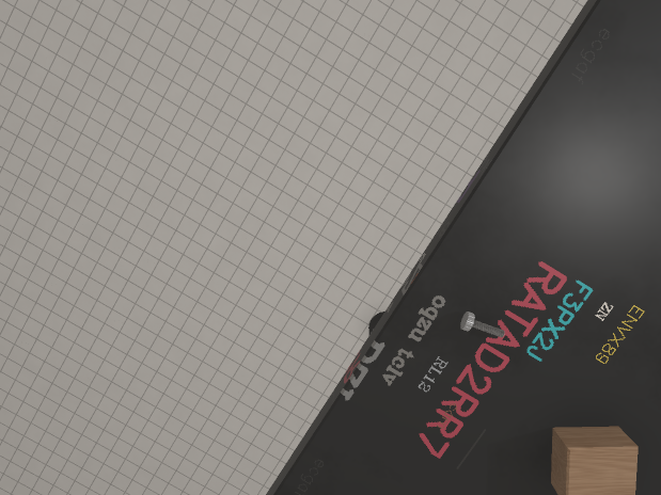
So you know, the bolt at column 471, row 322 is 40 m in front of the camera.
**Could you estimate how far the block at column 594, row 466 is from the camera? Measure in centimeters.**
Roughly 39.9 cm.

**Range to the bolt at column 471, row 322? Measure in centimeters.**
It looks closer to 40.4 cm, so I'd double-check that 40 m.

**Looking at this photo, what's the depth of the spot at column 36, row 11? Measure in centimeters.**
Roughly 128.8 cm.

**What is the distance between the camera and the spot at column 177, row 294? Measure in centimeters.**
Roughly 139.3 cm.

